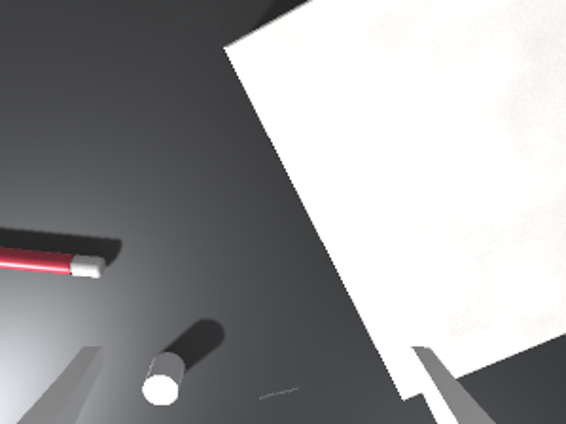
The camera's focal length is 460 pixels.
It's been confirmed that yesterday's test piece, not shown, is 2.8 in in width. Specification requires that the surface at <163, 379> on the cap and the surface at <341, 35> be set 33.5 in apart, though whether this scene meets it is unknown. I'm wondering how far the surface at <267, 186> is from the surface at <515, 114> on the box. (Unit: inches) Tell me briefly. Somewhere around 4.3 in.
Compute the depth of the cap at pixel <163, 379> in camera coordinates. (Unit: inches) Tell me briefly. The cap at pixel <163, 379> sits about 9.1 in away.
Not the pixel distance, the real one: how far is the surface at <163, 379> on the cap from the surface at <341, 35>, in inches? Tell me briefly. That's roughly 7.1 in.
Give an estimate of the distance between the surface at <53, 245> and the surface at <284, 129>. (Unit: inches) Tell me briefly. 5.5 in or so.
